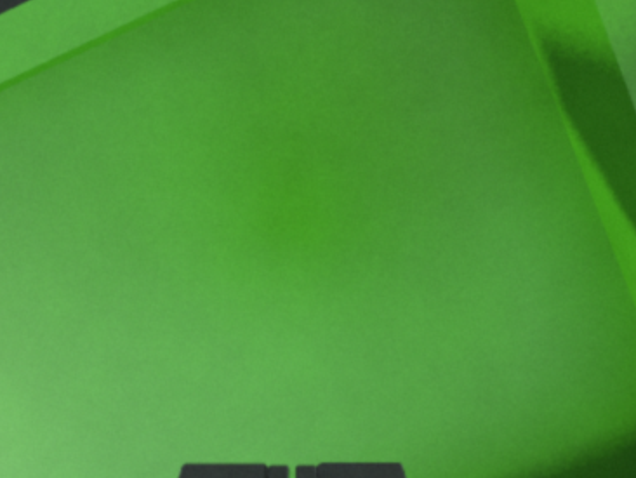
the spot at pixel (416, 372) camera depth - 15.4 centimetres
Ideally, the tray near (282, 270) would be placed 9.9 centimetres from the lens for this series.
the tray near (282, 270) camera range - 14.8 centimetres
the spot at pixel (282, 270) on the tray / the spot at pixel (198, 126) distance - 2.7 centimetres
